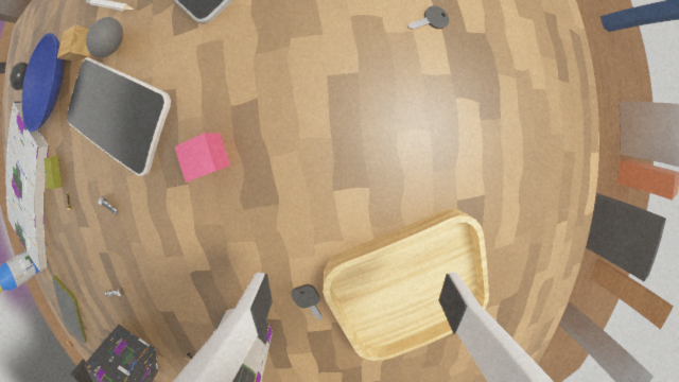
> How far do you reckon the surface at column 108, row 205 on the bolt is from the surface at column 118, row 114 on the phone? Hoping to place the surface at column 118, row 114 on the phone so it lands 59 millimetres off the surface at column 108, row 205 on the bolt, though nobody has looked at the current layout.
About 91 millimetres.
